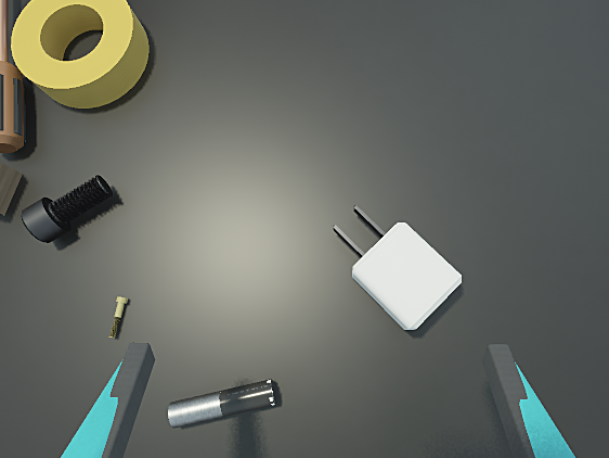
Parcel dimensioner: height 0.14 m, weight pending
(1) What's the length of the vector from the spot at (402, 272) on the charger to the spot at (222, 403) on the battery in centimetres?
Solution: 9.1 cm.
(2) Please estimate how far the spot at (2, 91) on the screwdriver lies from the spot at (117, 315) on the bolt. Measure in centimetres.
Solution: 12.4 cm.
